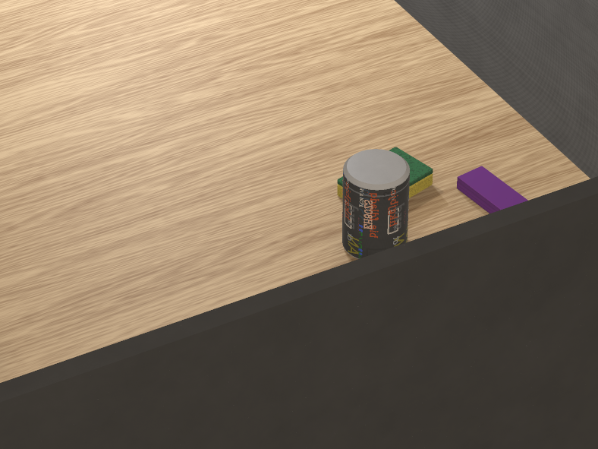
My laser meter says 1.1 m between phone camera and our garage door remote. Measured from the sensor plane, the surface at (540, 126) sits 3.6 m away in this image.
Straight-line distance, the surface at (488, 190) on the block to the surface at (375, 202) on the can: 0.24 m.
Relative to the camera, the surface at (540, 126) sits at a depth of 3.6 m.
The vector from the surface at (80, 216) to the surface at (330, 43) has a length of 0.59 m.
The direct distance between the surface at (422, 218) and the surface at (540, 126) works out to 0.81 m.
